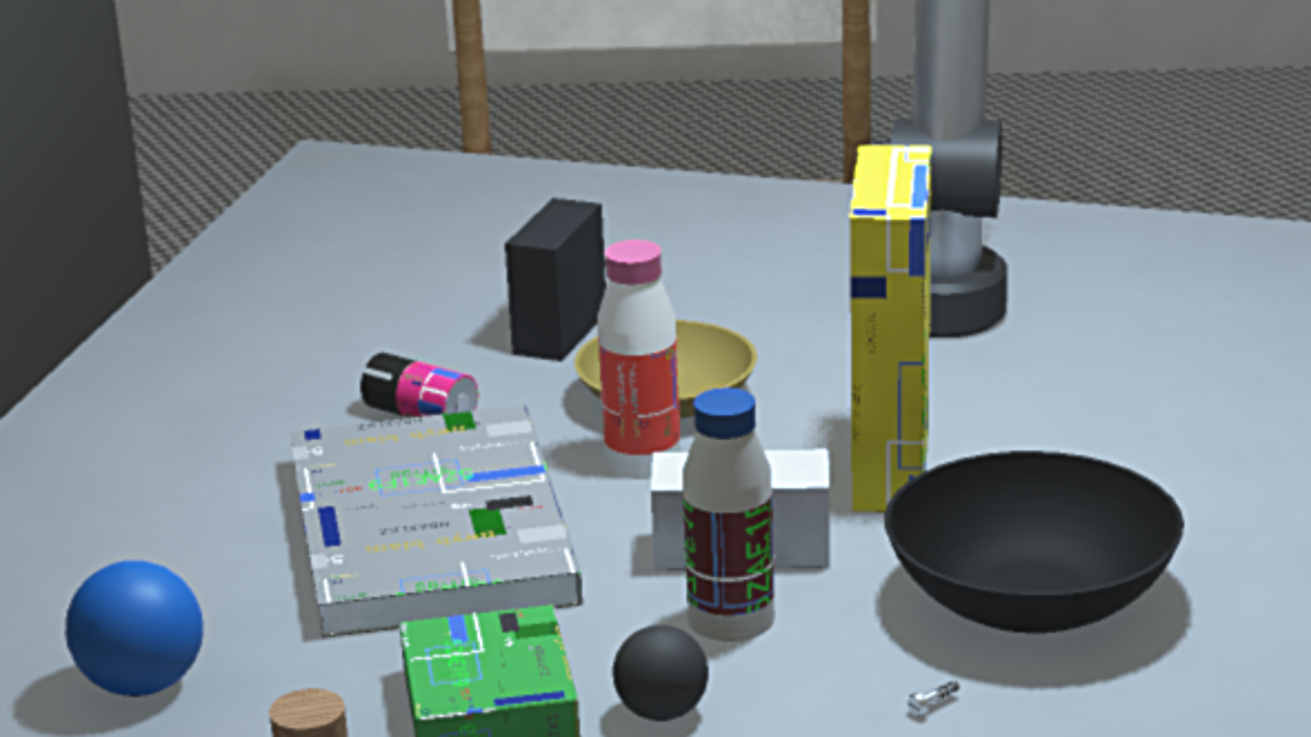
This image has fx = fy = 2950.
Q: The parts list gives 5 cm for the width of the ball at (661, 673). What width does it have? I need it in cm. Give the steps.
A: Physical span = 5.0 cm (as stated)
There's nothing to calculate: the width is 5.0 cm.
